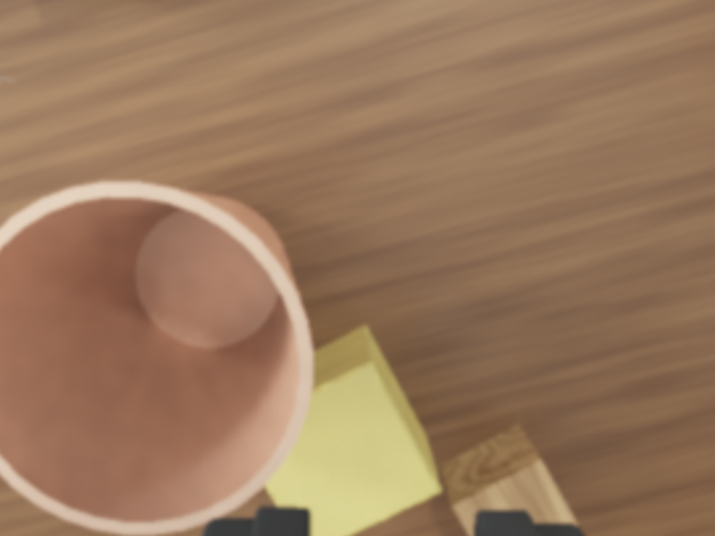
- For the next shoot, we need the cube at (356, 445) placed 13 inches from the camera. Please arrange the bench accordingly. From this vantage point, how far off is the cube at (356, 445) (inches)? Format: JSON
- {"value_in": 9.9}
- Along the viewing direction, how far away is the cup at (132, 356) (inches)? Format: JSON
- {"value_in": 10.3}
